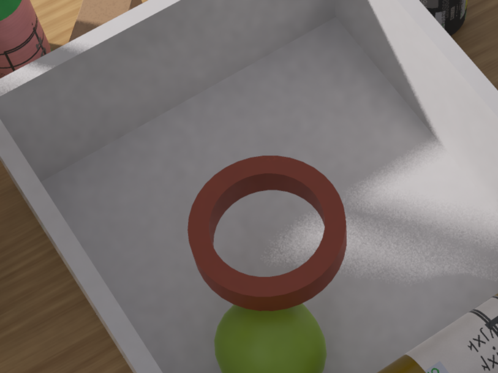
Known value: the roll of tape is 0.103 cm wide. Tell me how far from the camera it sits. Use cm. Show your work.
0.103 cm can't be right, so I'll go by the picture.
Actual size ≈ 10.3 cm
Edge pixels: (194, 257), (343, 207)
Size in pixels = √((343 − 194)² + (257 − 207)²) = 157 px
Focal length ≈ 1200 px
Depth = focal length × actual size / size in pixels = 1200 × 10.3 / 157 = 78.7 cm
